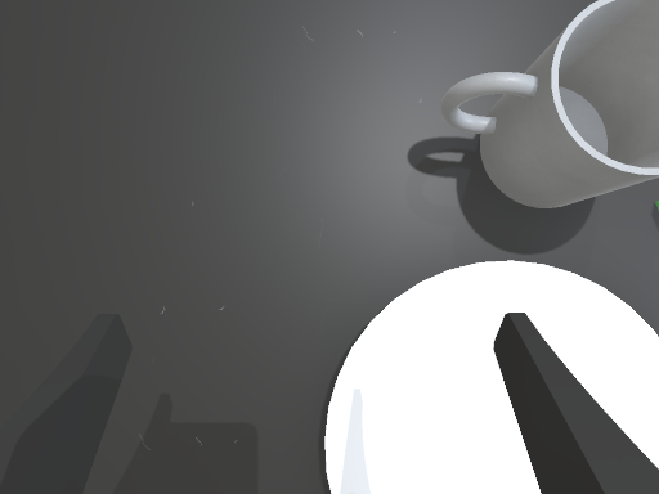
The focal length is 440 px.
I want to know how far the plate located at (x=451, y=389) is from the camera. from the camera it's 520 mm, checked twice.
520 mm.
